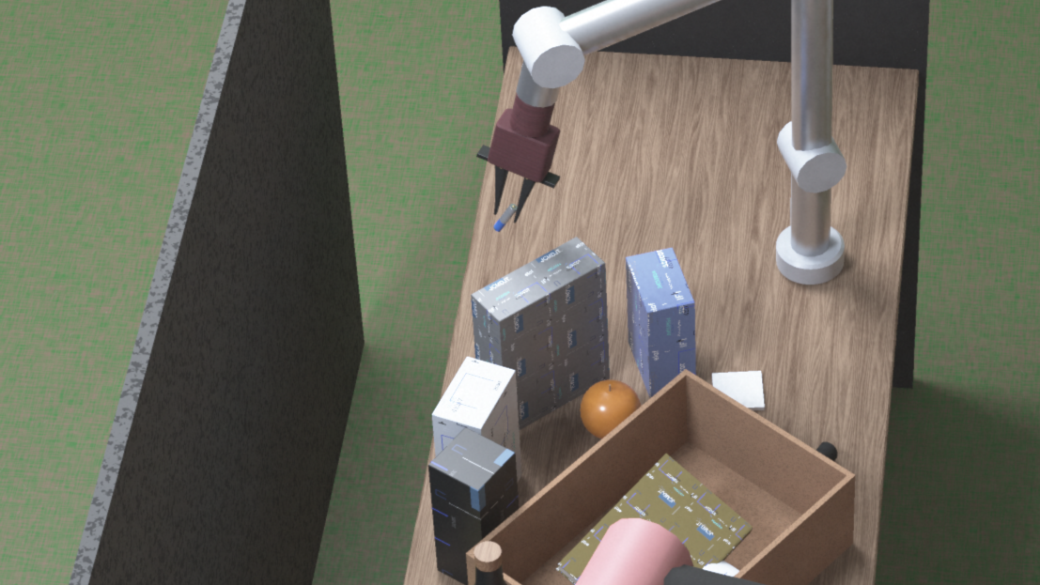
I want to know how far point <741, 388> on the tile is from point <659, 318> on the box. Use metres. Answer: 0.16
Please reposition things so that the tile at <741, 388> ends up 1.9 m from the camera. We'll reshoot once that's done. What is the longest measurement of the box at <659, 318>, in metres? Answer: 0.17
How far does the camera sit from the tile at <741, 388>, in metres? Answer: 4.77
